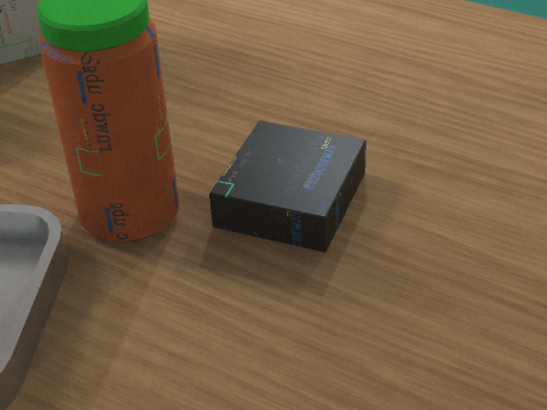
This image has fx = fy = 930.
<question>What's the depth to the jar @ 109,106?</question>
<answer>Roughly 495 mm.</answer>
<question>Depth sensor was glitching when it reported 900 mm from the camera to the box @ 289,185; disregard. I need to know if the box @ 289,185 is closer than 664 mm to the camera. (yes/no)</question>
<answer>Yes.</answer>
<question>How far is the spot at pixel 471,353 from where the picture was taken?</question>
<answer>Roughly 484 mm.</answer>
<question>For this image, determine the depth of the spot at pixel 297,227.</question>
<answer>Roughly 544 mm.</answer>
